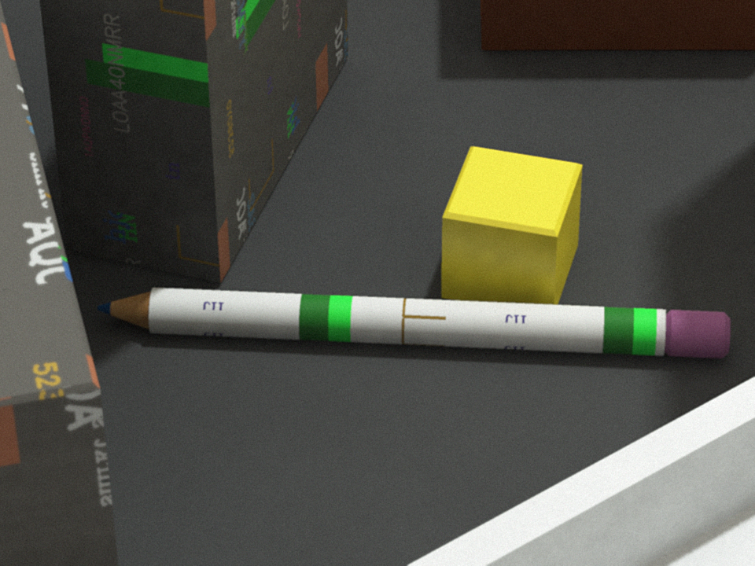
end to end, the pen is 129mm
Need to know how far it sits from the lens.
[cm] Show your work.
Physical size ~ 12.9 cm, as given
Opposite edges: (97, 308), (729, 335)
Apparent size = sqrt((729 - 97)**2 + (335 - 308)**2) = 633 px
Focal length ~ 2720 px
Depth = focal length * physical size / apparent size = 2720 * 12.9 / 633 = 55.4 cm
